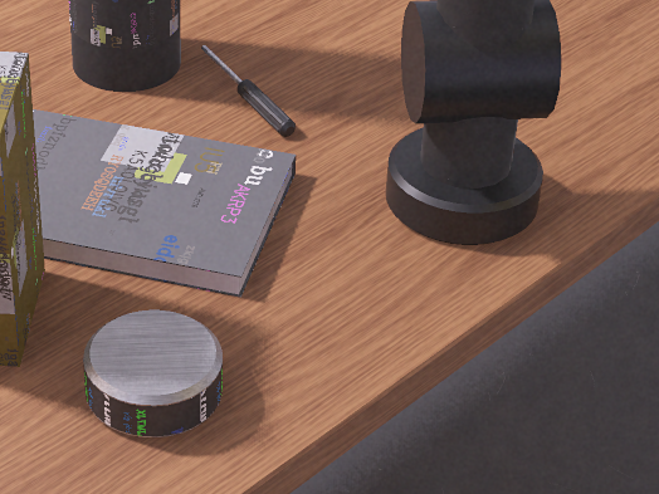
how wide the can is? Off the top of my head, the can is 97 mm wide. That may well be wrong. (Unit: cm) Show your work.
Distance ≈ 97.0 cm
Edges: (84, 373), (221, 373)
Size in the image = 221 - 84 = 137 px
Focal length ≈ 1620 px
Real size = distance · size in the image / focal length = 97.0 · 137 / 1620 = 8.2 cm
